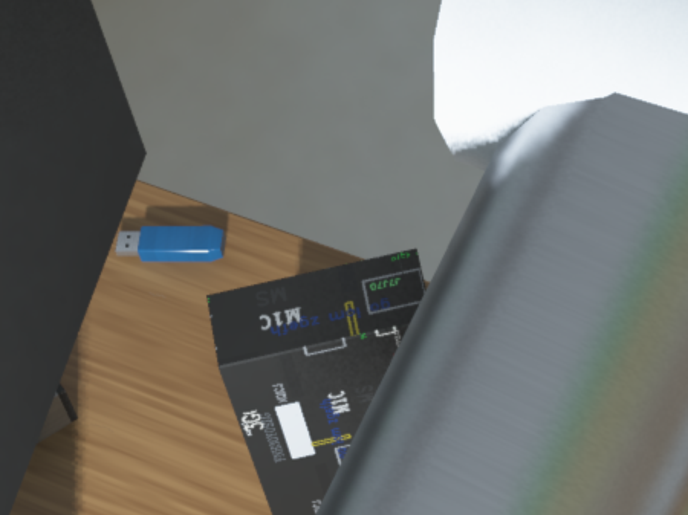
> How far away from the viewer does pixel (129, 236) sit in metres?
1.269 meters
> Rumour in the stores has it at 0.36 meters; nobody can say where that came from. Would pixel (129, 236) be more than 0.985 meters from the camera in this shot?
Yes
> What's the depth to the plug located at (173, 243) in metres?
1.259 meters
